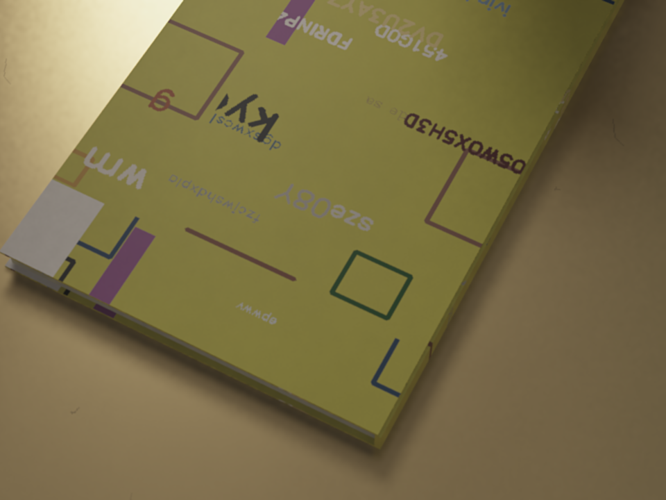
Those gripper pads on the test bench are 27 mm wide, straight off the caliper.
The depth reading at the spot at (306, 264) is 459 mm.
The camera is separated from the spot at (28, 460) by 439 mm.
